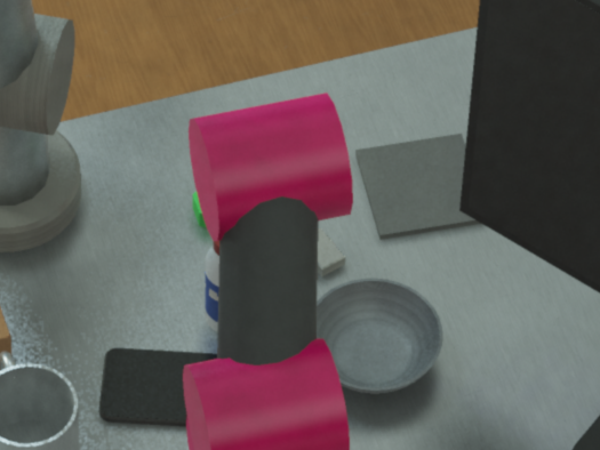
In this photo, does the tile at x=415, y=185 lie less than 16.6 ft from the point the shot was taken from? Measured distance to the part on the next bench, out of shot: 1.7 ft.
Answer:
Yep
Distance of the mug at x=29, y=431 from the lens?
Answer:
10.3 ft
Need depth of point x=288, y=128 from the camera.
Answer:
8.6 ft
